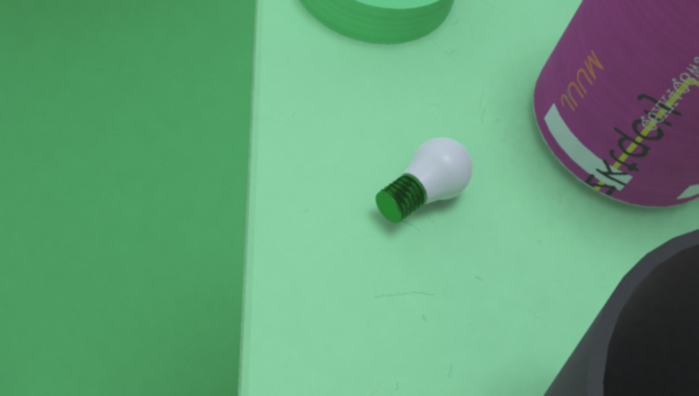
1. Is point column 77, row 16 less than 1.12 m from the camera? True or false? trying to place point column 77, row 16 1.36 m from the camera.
false
